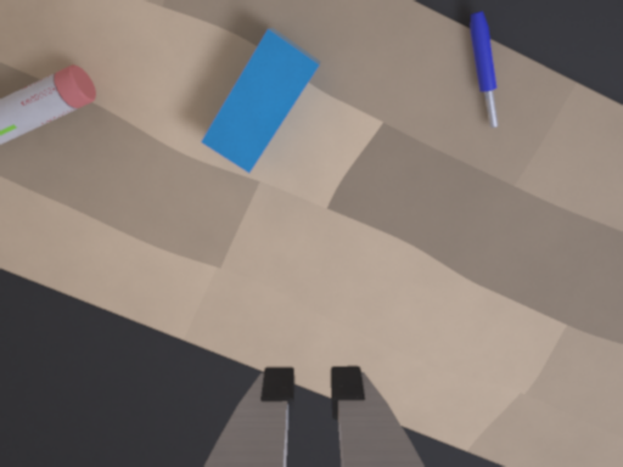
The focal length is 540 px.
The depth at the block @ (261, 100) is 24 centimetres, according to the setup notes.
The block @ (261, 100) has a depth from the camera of 24 centimetres.
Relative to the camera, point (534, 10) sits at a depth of 24 centimetres.
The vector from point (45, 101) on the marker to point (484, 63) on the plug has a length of 20 centimetres.
